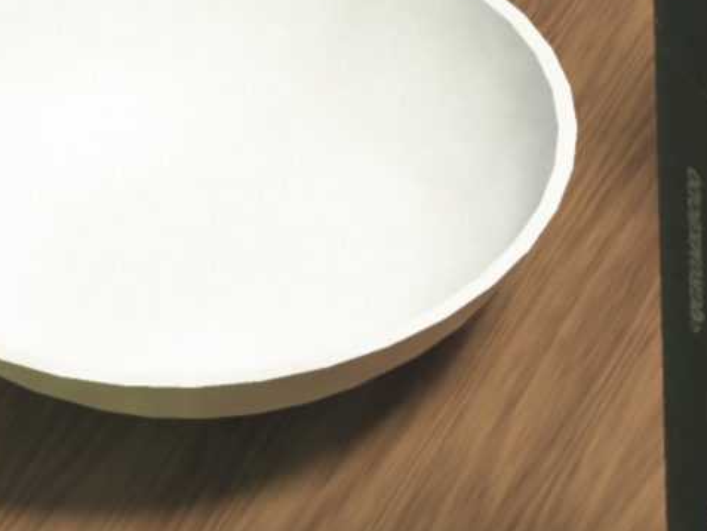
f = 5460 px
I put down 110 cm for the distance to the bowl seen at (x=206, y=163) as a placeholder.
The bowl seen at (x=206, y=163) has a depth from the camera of 96.8 cm.
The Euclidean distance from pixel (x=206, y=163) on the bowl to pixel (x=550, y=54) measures 6.8 cm.
